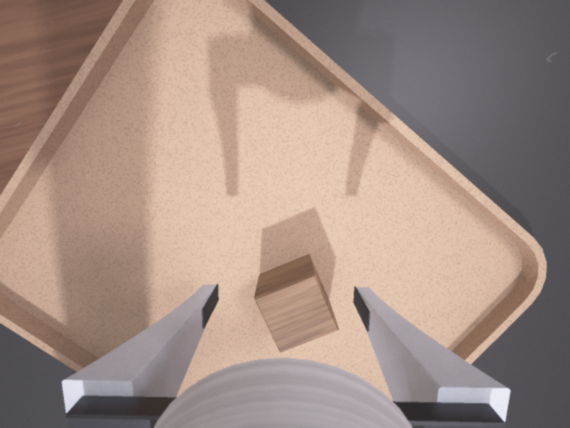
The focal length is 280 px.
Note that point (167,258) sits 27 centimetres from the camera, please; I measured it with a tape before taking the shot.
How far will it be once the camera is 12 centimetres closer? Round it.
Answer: That comes to 15 centimetres.
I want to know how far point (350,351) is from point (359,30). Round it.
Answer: I get 30 centimetres.
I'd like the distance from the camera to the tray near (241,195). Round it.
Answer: 26 centimetres from the camera.
